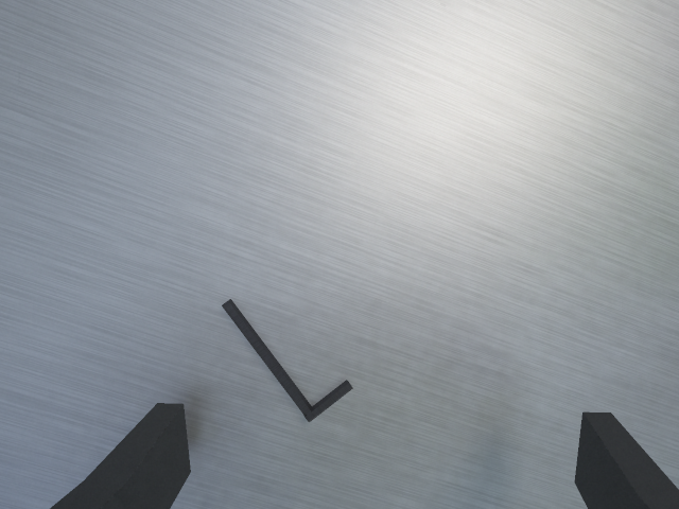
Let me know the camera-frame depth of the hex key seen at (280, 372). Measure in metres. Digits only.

0.146

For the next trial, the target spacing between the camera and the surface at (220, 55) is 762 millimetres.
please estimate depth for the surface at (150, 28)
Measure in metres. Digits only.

0.148

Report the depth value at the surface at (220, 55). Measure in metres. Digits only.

0.15

